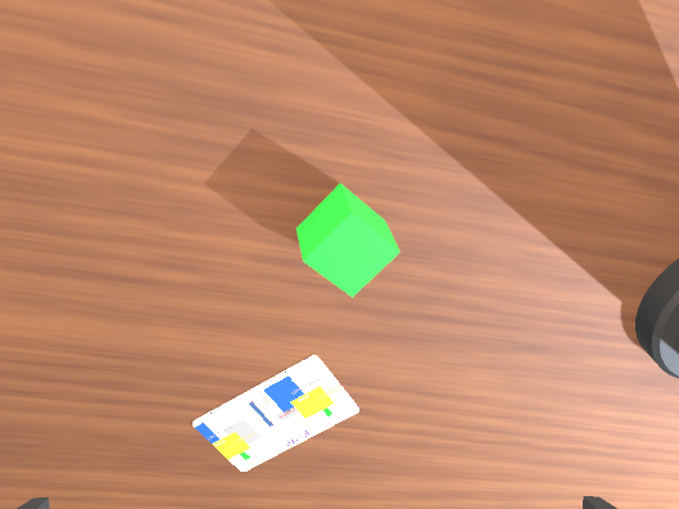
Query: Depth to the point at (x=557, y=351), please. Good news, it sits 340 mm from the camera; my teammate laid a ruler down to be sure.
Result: 340 mm
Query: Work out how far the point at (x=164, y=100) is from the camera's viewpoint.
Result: about 241 mm
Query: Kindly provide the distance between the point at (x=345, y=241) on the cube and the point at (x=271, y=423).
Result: about 131 mm
